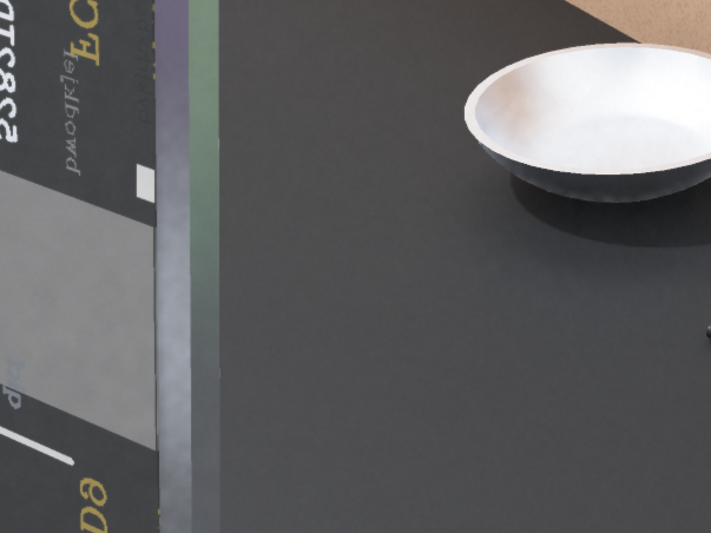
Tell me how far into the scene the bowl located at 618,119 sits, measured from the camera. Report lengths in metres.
about 0.885 m

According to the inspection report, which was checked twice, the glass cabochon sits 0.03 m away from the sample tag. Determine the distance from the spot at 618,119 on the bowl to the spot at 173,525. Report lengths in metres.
about 0.304 m

